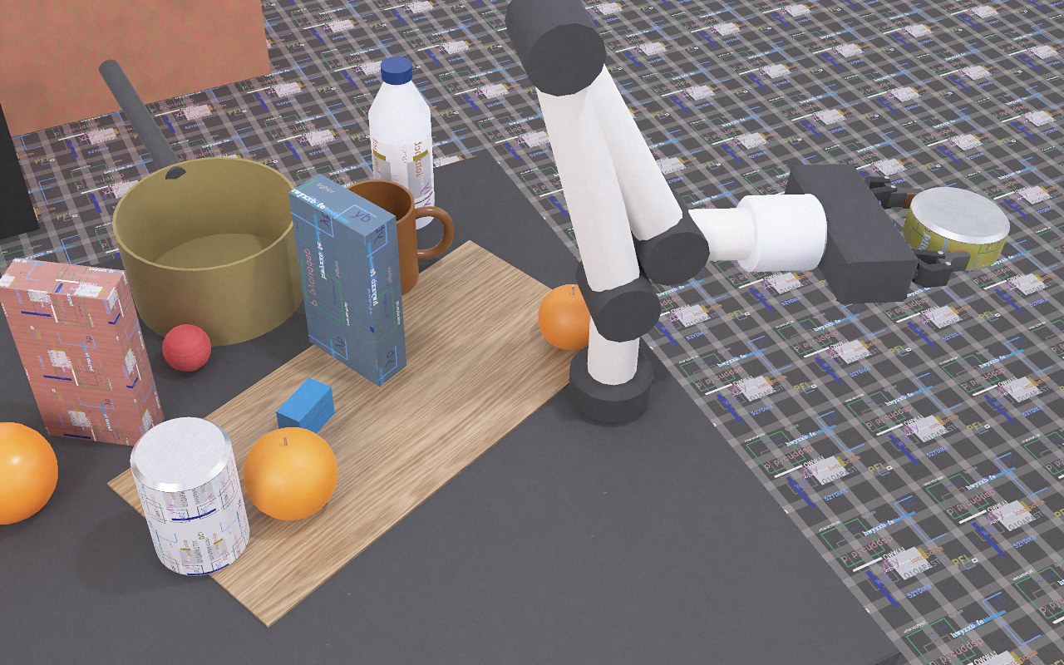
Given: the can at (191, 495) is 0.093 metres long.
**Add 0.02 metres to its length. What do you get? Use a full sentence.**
It works out to 0.113 metres.

